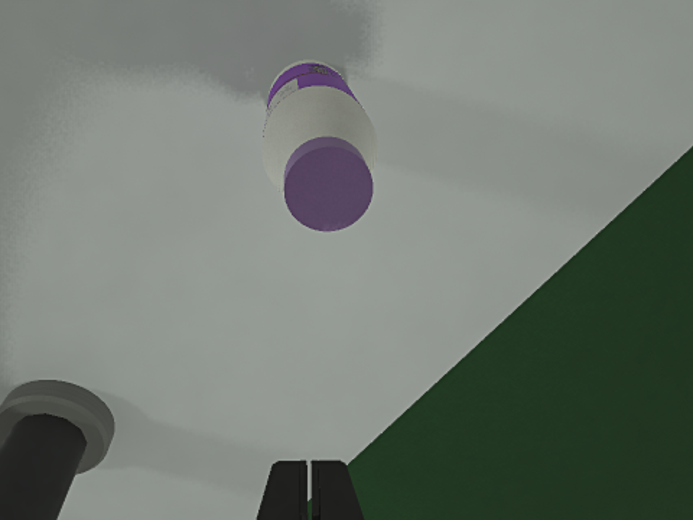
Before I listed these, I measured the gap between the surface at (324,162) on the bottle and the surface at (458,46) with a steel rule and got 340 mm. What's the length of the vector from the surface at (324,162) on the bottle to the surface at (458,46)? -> 340 mm.
